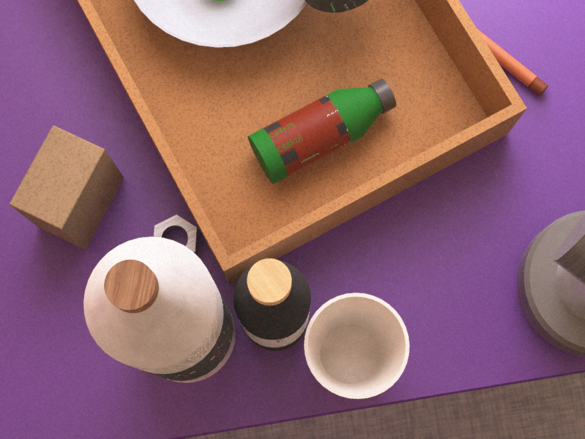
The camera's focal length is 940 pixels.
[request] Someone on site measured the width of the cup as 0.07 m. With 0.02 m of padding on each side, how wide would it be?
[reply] 0.11 m
